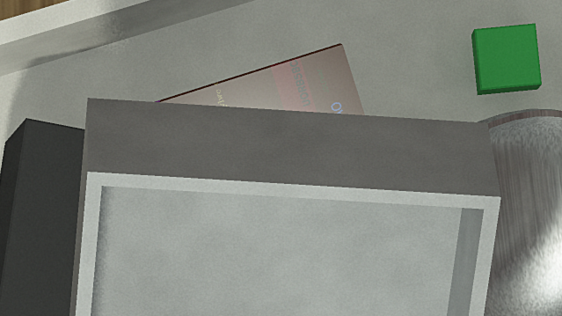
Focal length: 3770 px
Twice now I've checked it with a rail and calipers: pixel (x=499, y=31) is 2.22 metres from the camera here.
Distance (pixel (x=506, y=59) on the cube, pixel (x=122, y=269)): 0.31 metres
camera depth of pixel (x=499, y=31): 2.22 metres
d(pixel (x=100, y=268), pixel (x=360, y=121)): 0.17 metres
